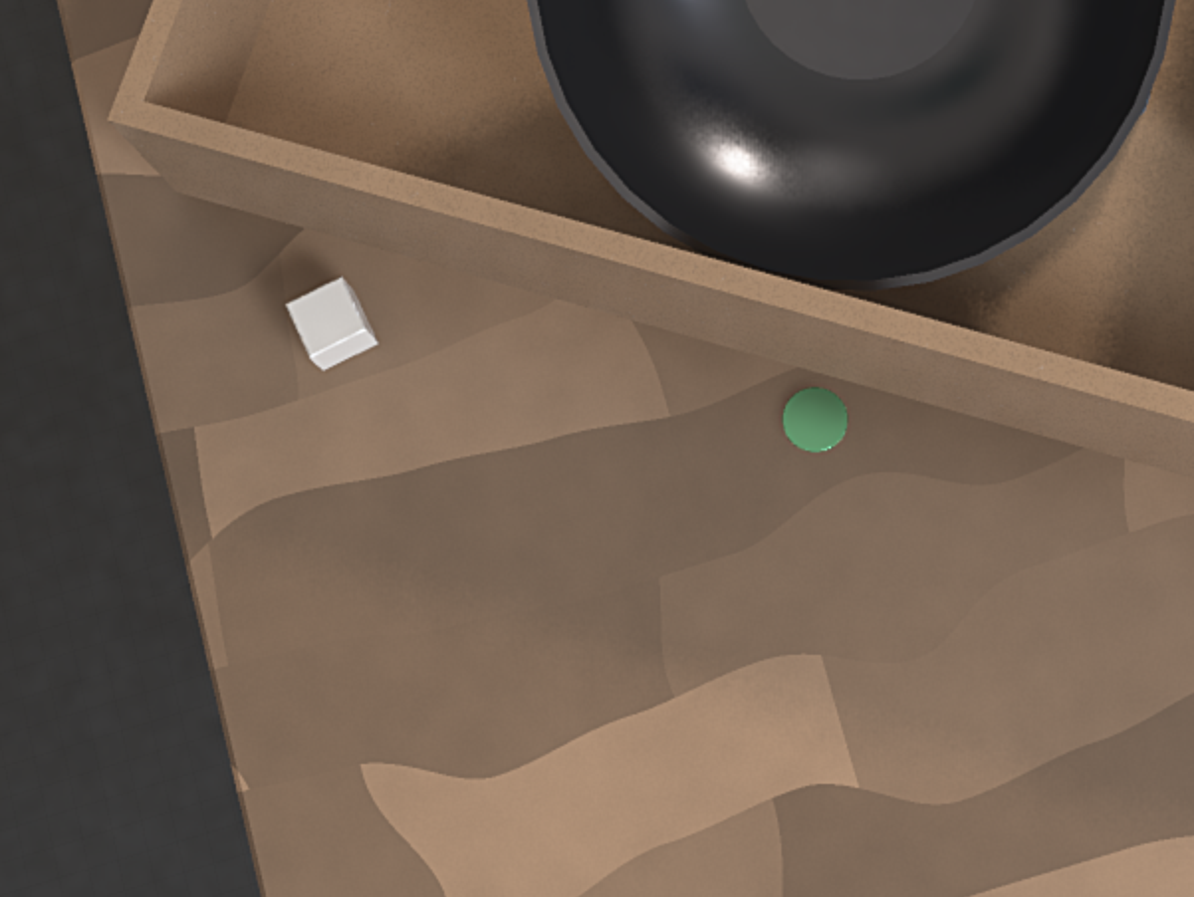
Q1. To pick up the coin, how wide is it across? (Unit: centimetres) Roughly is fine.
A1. ~2 cm

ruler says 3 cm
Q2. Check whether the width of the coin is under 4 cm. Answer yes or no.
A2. yes

